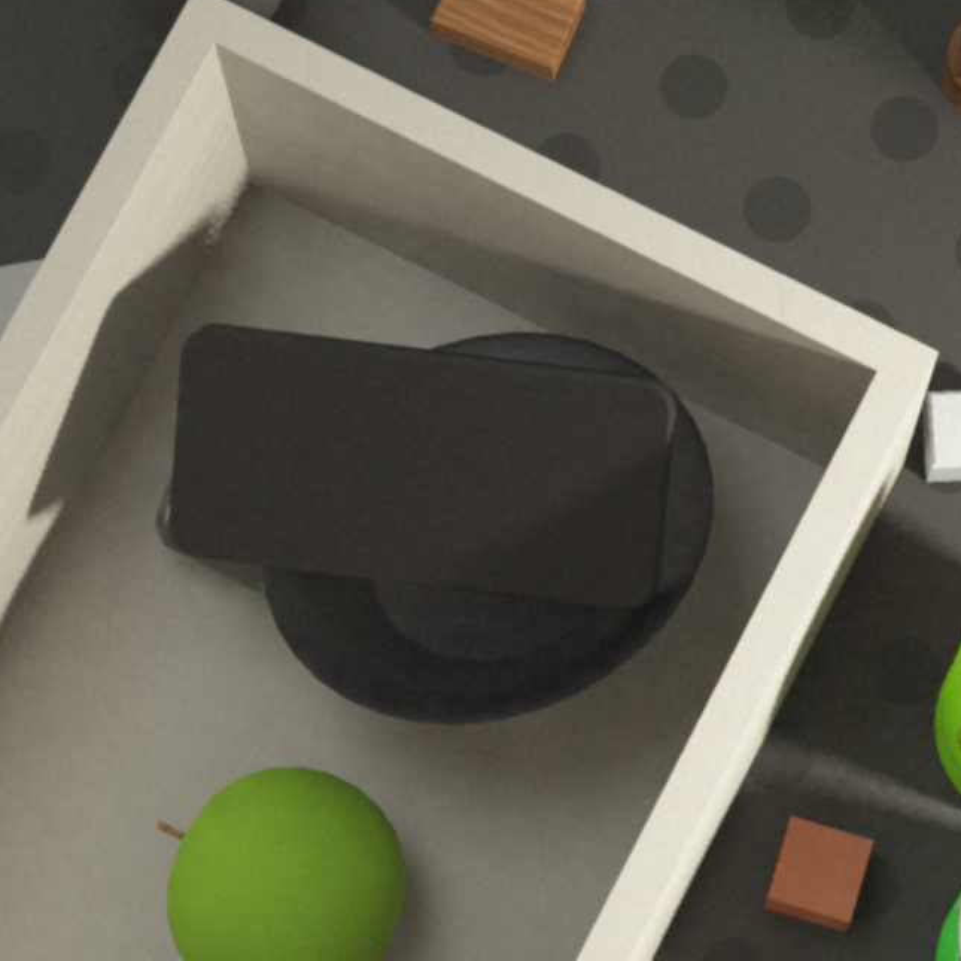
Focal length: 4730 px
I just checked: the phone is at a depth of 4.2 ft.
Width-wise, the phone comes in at 0.2 ft.
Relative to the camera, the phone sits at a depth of 4.2 ft.
